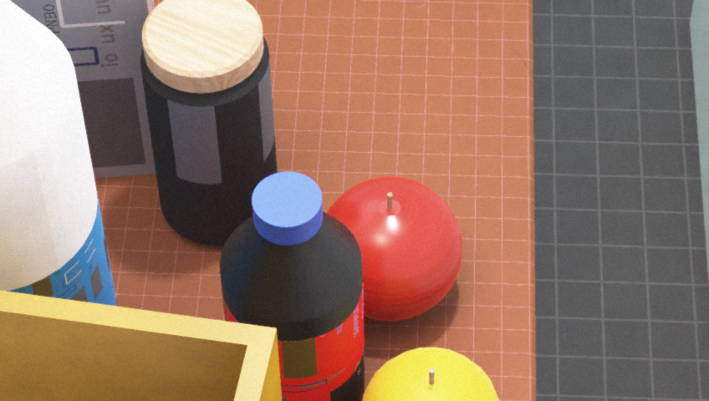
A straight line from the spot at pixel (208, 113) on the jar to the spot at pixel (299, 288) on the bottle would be 117 mm long.
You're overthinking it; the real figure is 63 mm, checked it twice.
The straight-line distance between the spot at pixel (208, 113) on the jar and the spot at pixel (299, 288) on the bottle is 63 mm.
